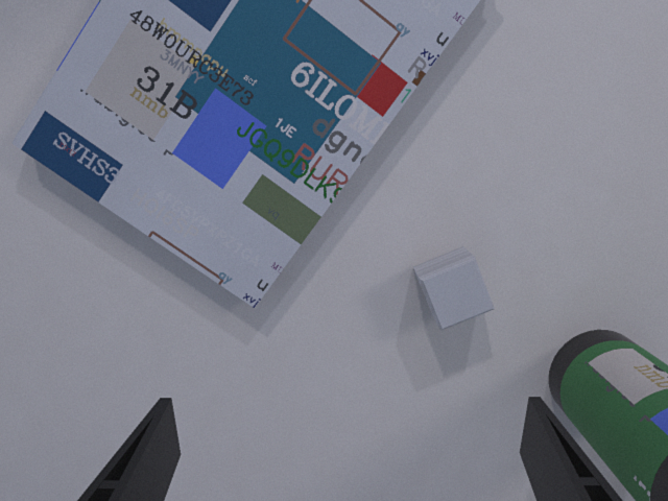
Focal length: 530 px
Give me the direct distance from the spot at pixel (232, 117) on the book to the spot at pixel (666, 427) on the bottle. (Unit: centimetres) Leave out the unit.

19.8

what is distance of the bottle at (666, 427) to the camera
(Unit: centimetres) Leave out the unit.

17.5

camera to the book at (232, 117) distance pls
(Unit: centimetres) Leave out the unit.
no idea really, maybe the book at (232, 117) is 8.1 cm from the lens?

22.3

